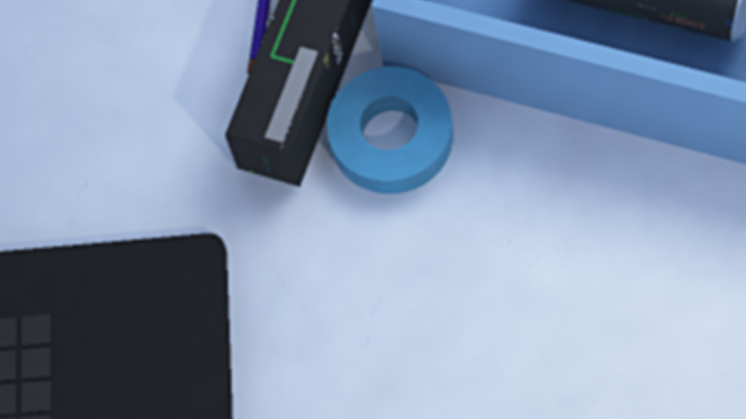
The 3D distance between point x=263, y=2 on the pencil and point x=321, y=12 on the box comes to 6.3cm.
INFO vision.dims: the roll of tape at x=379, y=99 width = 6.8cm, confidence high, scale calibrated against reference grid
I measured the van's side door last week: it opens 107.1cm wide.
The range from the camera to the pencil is 117.7cm.
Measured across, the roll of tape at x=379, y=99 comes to 6.8cm.
